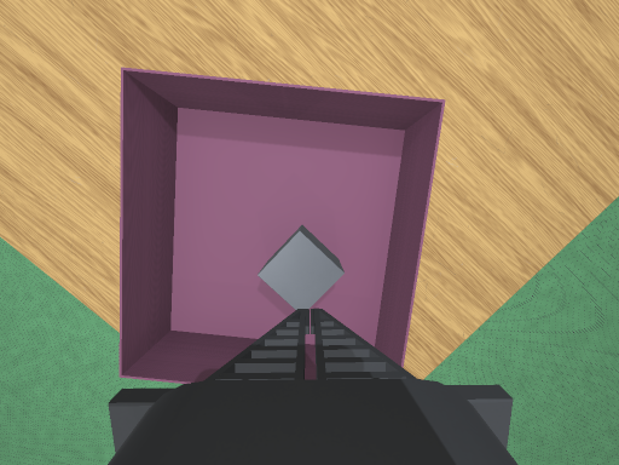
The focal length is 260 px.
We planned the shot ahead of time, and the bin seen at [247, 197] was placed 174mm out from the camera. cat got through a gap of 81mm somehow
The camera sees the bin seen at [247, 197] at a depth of 174mm.
